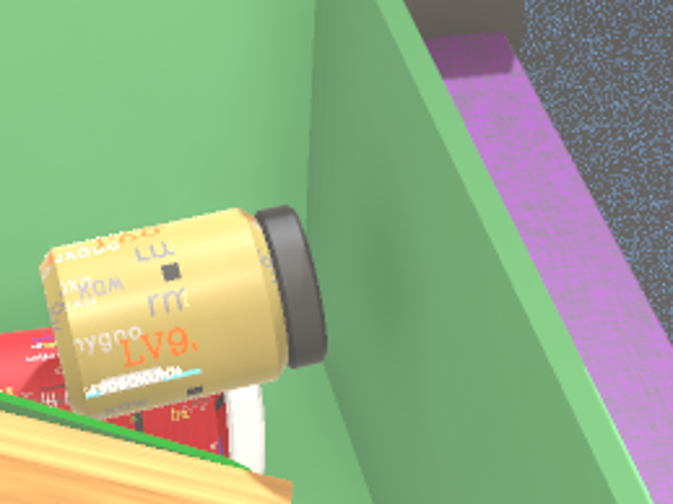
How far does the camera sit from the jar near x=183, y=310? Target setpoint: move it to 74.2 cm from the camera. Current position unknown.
approx. 76 cm
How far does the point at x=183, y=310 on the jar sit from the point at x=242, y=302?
approx. 2.2 cm
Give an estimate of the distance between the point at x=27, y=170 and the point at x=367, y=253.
approx. 16 cm
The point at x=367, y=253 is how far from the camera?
approx. 83.5 cm
